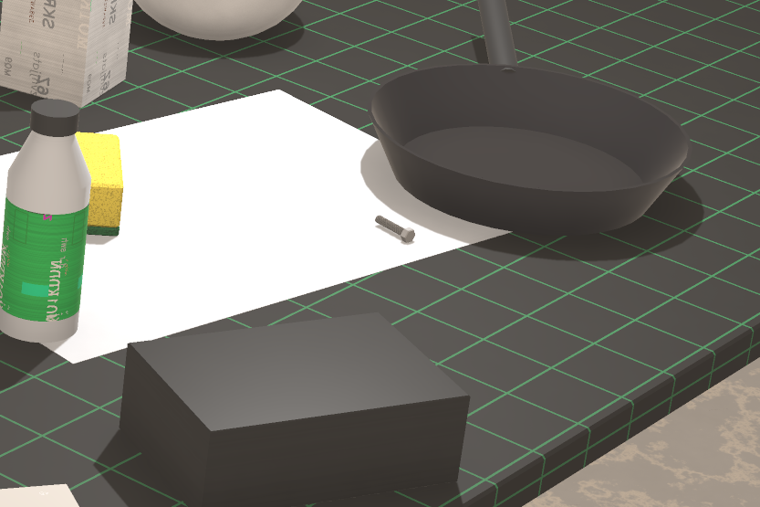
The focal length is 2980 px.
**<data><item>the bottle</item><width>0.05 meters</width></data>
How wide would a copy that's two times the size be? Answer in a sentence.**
Going by the figure you gave, it's 0.1 meters.

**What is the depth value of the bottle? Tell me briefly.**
1.81 meters.

